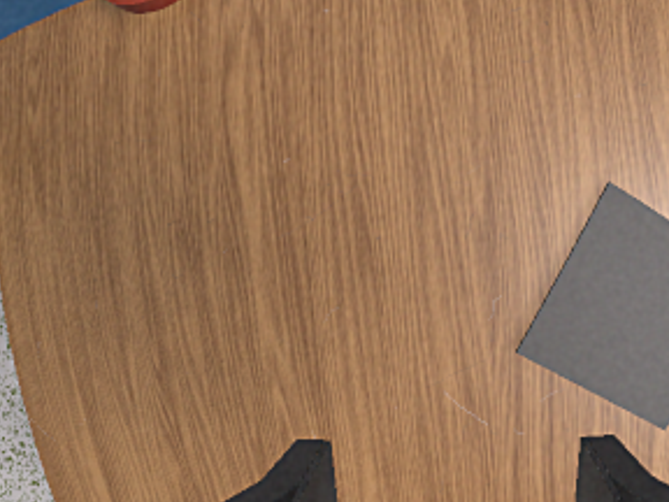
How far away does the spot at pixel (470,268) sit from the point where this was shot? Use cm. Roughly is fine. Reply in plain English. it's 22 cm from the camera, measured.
22 cm, going by the figure you gave.
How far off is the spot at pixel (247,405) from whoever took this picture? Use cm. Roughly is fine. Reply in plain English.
24 cm from the camera.
